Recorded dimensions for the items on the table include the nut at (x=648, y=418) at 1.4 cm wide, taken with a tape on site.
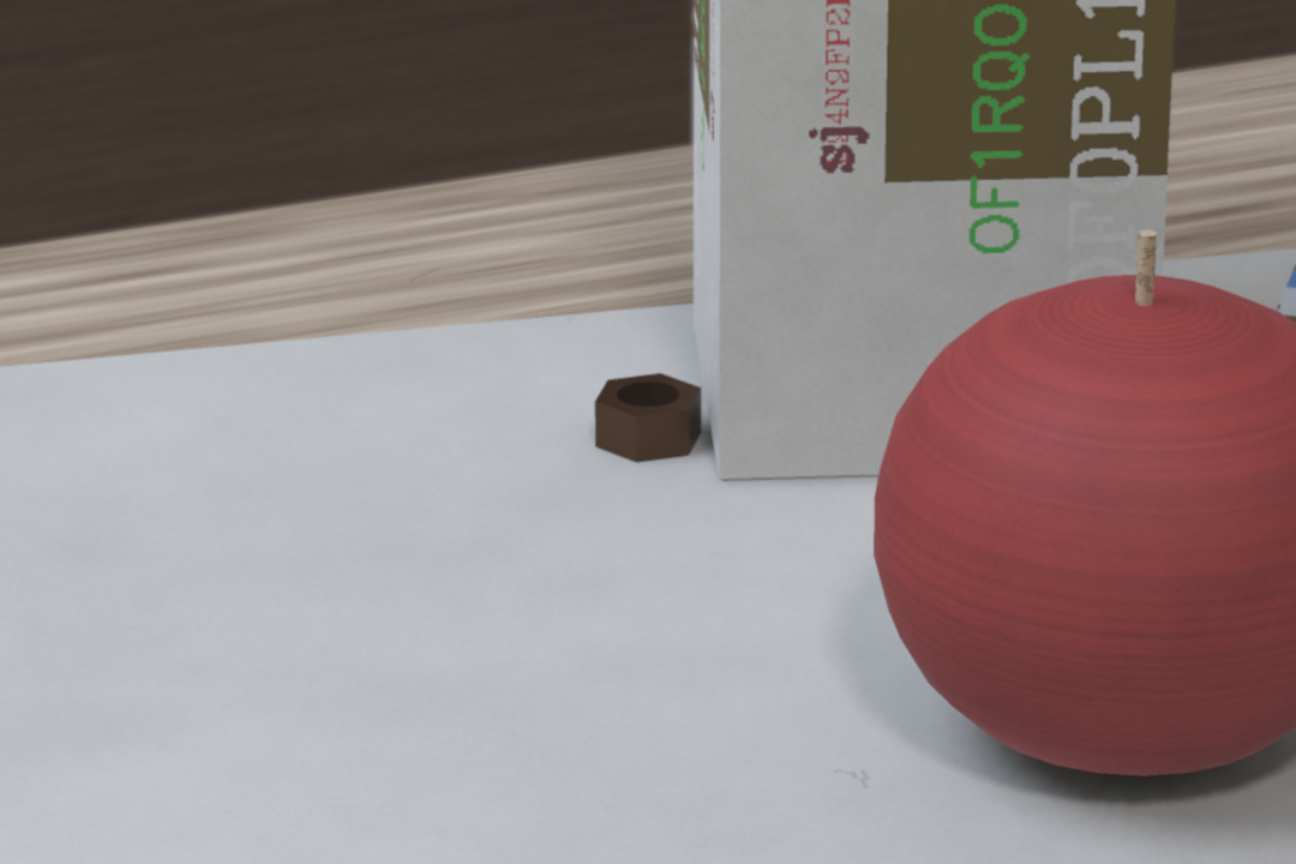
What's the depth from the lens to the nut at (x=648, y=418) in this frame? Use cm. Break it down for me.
Real size ~ 1.4 cm (from the question)
Edges: (595, 418), (700, 418)
Size in pixels = 700 - 595 = 105 px
Focal length ~ 4240 px
Depth = focal length * real size / size in pixels = 4240 * 1.4 / 105 = 56.5 cm
